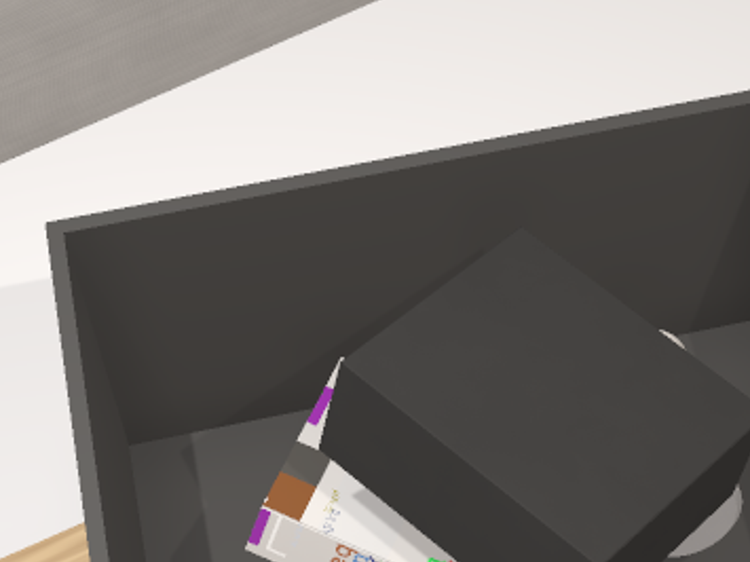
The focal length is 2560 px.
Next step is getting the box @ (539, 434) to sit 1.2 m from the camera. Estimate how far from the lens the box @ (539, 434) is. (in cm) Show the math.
True span ≈ 18.0 cm
Opposite edges: (402, 316), (679, 541)
Span in pixels = sqrt((679 - 402)^2 + (541 - 316)^2) = 357 px
Distance from the camera = focal length * true span / span in pixels = 2560 * 18.0 / 357 = 129.1 cm
